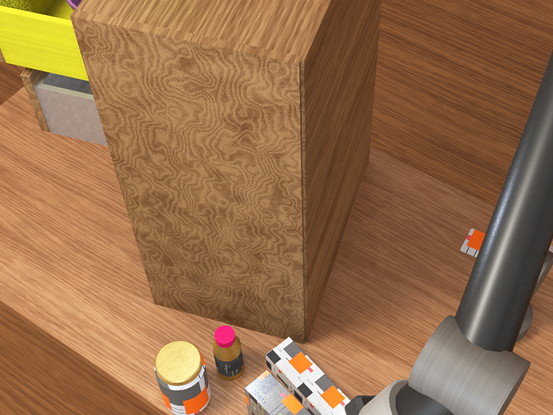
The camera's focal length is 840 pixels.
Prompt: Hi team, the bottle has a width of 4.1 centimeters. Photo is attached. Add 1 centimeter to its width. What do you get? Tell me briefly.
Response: That would be 5.1 centimeters.

